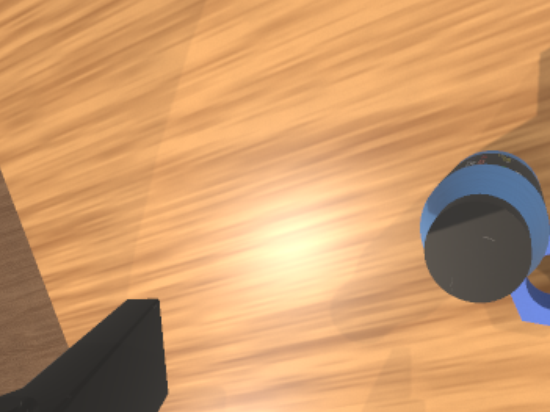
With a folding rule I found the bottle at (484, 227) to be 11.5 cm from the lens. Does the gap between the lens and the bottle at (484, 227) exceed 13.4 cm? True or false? False
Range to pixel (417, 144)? The depth of pixel (417, 144) is 19.1 cm.
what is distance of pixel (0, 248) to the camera Measured from the camera, pixel (0, 248) is 114.1 cm away.
